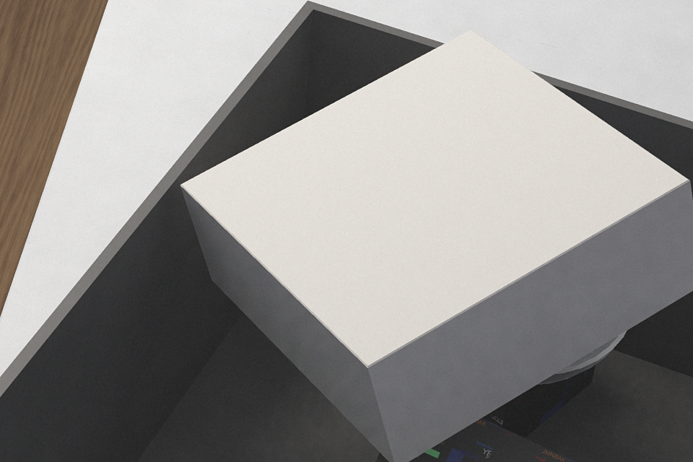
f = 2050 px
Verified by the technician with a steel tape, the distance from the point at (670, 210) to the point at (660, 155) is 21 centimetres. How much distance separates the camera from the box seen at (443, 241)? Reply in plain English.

118 centimetres.

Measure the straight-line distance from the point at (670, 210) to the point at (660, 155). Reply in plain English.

That's given as 21 centimetres.

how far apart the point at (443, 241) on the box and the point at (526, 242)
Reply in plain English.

It comes to 5 centimetres.

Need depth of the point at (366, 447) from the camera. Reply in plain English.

142 centimetres from the camera.

